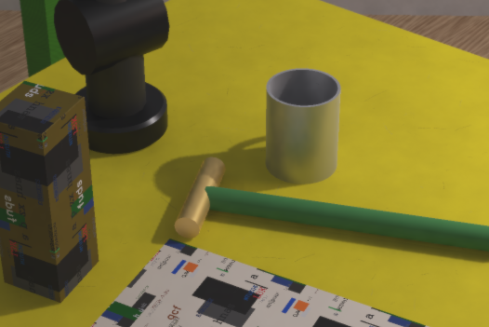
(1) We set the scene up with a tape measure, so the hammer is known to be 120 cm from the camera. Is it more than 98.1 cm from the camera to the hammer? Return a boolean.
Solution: true
